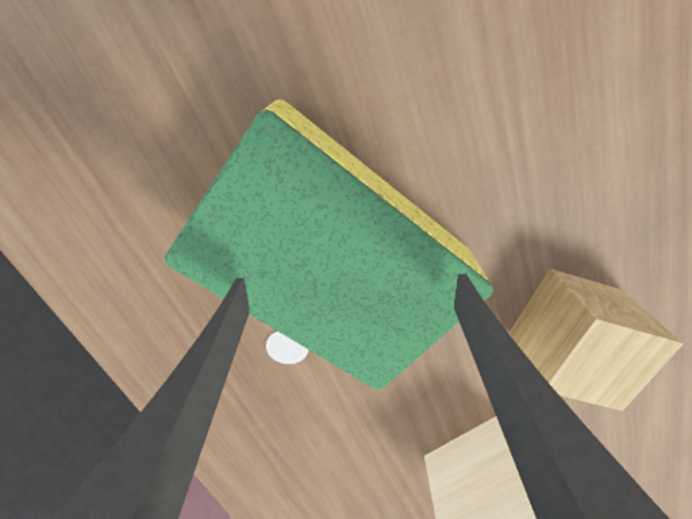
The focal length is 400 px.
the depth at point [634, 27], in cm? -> About 14.9 cm from the camera.
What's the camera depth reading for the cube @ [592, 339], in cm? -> That's 16.6 cm.
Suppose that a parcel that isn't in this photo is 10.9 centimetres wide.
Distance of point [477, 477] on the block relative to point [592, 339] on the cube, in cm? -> Approximately 11.3 cm.
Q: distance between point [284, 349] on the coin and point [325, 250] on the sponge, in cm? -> It comes to 8.9 cm.
